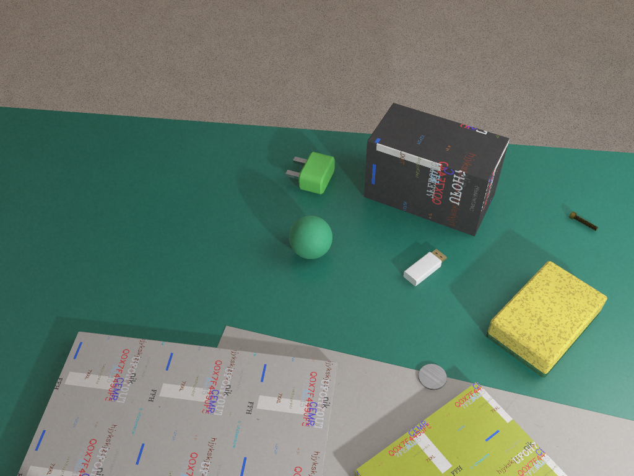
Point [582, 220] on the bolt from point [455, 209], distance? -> approx. 13.7 cm
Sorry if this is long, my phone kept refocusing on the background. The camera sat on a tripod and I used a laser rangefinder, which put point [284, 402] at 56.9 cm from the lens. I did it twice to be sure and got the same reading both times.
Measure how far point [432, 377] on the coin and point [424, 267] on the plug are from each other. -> approx. 11.5 cm
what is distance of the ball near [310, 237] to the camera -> approx. 65 cm
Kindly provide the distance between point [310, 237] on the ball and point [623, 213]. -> approx. 33.4 cm
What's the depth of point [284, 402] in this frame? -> 56.9 cm
